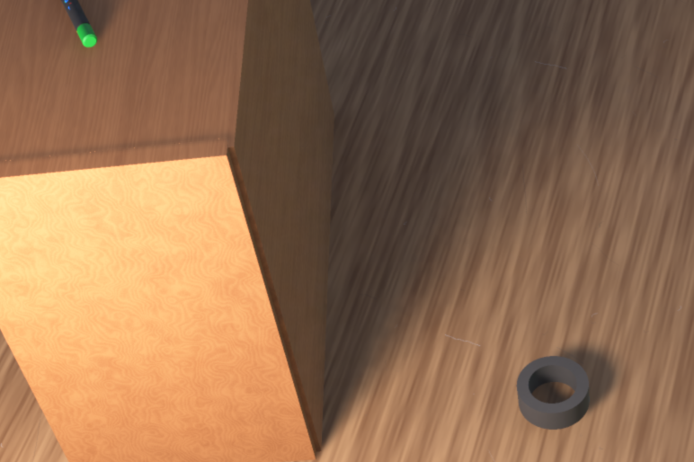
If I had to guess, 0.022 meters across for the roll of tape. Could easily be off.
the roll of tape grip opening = 0.046 meters
